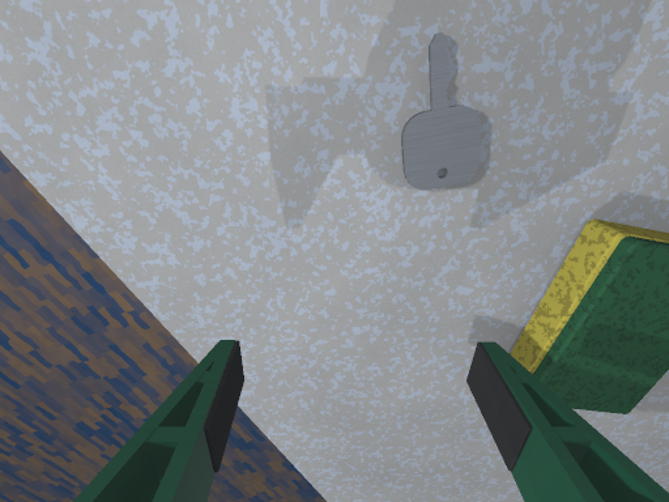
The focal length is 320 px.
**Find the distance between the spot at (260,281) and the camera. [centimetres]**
14.4 cm.

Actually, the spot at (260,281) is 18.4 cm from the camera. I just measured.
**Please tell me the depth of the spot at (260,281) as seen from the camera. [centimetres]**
18.4 cm.

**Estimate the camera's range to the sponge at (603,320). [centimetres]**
16.7 cm.

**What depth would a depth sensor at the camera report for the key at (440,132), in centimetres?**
14.8 cm.

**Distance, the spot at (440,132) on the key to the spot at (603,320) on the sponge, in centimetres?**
12.9 cm.

